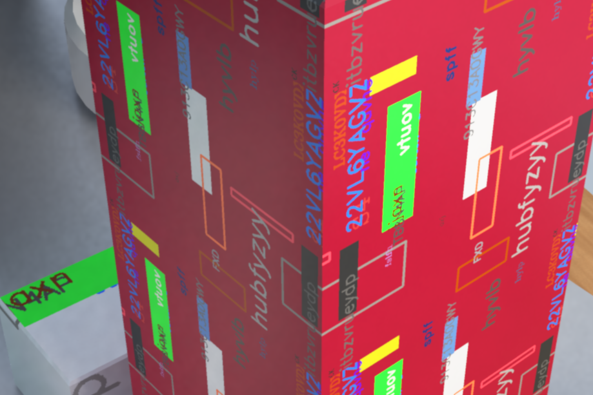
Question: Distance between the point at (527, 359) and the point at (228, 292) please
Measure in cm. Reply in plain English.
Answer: That's roughly 7.7 cm.

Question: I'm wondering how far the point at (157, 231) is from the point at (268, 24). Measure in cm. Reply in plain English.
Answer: ~7.5 cm

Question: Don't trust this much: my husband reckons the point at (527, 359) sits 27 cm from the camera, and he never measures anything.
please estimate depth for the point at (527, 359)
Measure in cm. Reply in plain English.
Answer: 27.2 cm.

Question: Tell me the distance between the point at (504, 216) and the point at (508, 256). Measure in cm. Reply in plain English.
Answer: About 1.2 cm apart.

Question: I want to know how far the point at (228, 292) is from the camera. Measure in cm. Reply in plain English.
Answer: Its depth is about 23.5 cm.

